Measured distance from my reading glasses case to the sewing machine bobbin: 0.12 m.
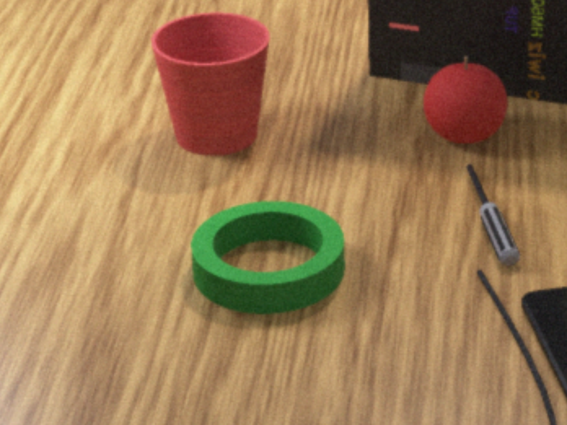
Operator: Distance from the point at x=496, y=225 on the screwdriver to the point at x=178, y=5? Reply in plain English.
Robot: I get 0.48 m.
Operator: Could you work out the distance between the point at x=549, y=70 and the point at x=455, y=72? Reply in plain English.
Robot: ~0.1 m
